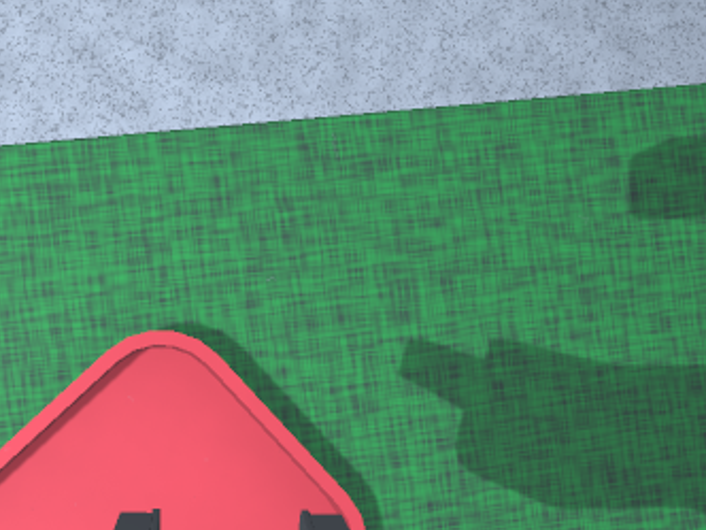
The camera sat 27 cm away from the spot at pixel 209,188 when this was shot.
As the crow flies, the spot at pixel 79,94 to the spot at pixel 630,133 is 69 cm.
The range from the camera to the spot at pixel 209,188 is 27 cm.
